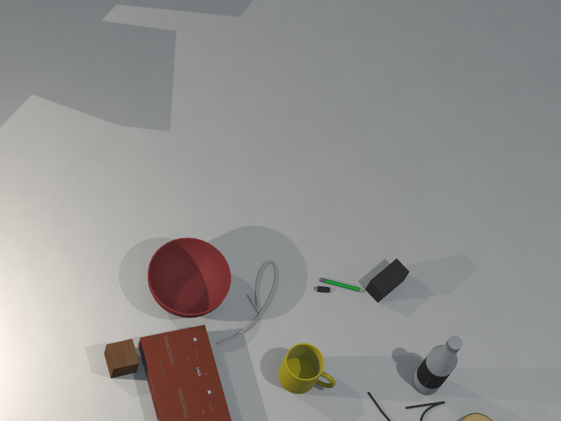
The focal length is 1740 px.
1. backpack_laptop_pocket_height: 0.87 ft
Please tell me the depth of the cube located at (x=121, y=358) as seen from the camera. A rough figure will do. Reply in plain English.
Looks like 11 ft.
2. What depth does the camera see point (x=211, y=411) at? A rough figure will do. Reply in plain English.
Its depth is about 11 ft.
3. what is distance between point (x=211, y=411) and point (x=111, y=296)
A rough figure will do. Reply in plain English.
Around 1 ft, point to point.
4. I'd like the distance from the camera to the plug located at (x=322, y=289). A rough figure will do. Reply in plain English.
Roughly 12 ft from the viewpoint.
